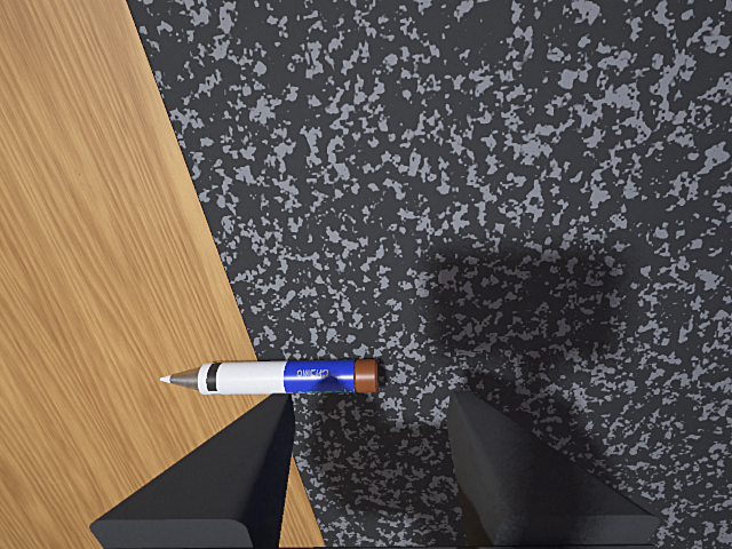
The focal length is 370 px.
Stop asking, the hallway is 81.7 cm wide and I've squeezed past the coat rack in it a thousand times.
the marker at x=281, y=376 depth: 15.1 cm
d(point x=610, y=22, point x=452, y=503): 20.5 cm
